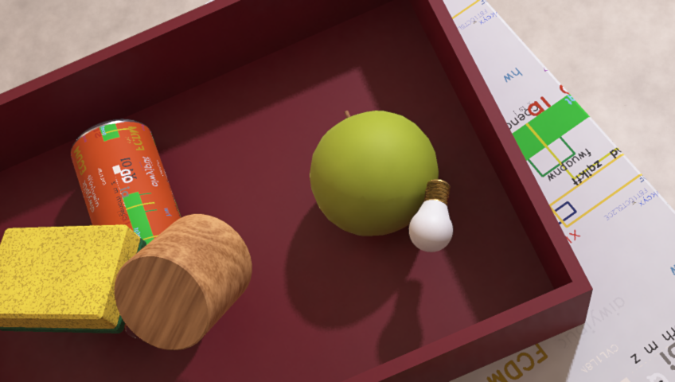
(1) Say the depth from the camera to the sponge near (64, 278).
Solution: 58.9 cm
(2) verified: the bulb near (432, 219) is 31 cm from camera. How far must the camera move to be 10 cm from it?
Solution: 21 cm
